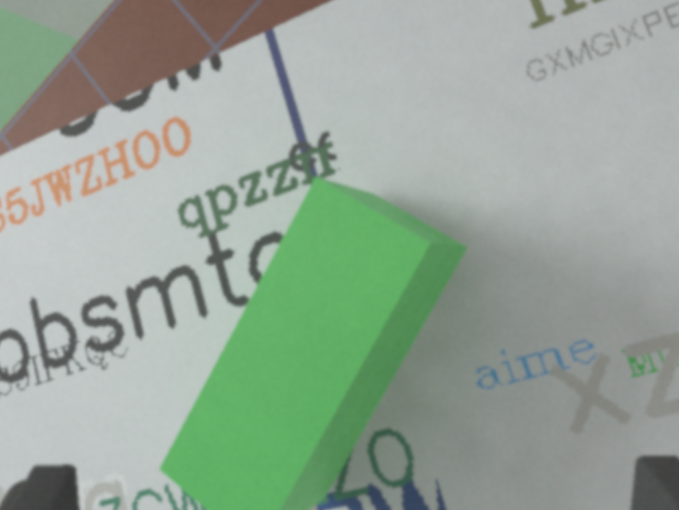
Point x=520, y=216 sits 0.223 meters from the camera.
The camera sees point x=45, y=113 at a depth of 0.281 meters.
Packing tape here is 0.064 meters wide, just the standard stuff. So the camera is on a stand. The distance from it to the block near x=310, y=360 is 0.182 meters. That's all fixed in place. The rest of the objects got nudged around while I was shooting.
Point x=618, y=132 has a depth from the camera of 0.203 meters.
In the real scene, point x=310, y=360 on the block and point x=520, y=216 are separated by 0.072 meters, point to point.
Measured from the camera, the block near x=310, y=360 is 0.182 meters away.
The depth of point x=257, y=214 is 0.238 meters.
